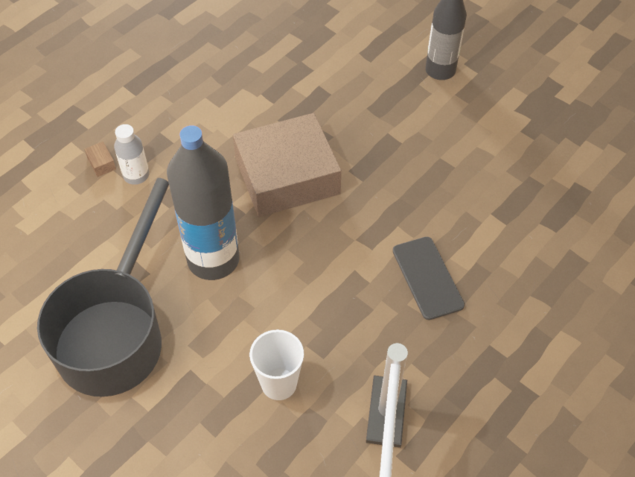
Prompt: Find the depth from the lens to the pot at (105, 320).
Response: 133.8 centimeters

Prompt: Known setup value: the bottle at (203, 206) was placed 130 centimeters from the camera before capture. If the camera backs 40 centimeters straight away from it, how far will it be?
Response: 170 centimeters

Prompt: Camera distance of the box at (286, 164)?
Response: 153.2 centimeters

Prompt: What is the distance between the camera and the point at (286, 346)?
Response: 132.7 centimeters

